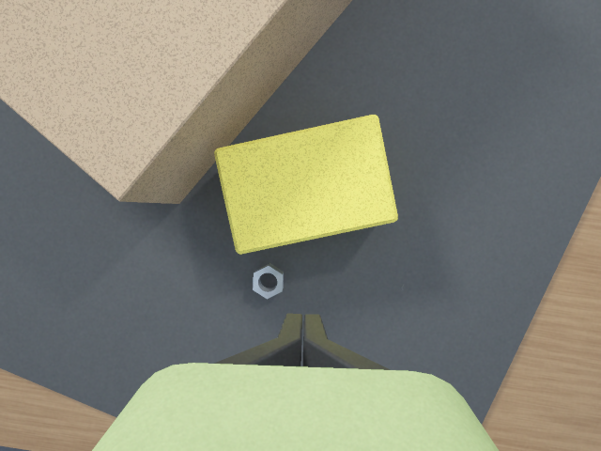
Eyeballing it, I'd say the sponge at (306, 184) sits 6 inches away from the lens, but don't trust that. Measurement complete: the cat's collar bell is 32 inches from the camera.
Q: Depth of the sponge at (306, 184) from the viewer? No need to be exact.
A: 7 inches.
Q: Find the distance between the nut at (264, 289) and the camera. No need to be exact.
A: 8 inches.
